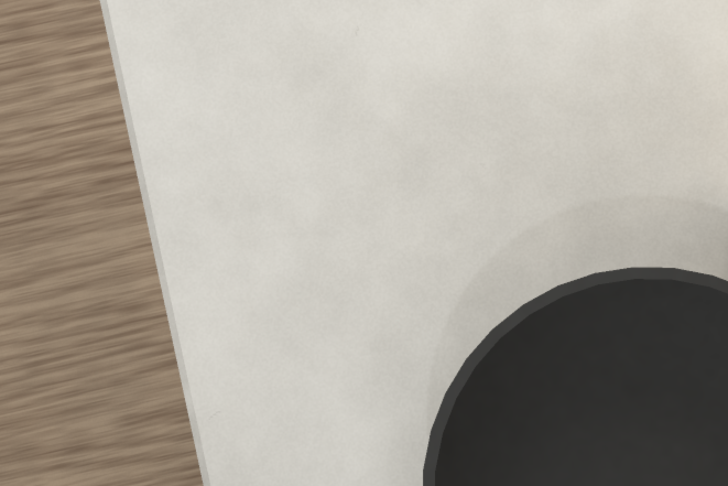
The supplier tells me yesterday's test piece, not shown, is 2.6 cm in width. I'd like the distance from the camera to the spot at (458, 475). 55.7 cm
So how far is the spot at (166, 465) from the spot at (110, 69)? 22.6 cm
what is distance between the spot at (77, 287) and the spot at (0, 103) 11.4 cm
